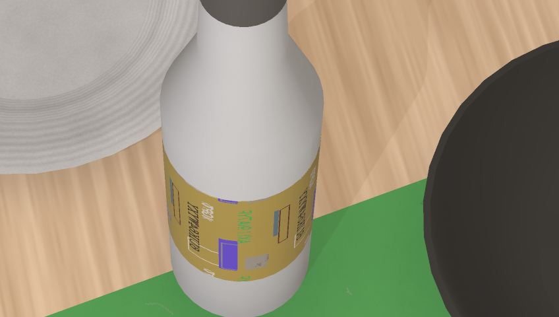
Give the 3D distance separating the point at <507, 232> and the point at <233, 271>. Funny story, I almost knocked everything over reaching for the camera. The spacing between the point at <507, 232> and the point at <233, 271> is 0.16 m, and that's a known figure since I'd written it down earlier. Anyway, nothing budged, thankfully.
0.16 m
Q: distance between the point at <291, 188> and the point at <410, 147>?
0.18 m
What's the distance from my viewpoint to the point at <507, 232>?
0.95 m
